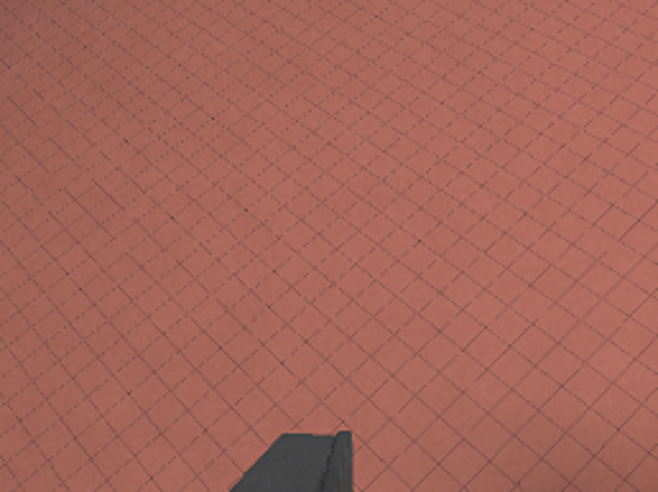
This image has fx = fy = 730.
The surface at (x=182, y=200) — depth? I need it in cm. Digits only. 31.5
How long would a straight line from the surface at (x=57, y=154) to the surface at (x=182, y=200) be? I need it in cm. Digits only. 7.5
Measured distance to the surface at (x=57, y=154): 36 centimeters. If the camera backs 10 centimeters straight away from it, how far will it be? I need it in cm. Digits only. 46
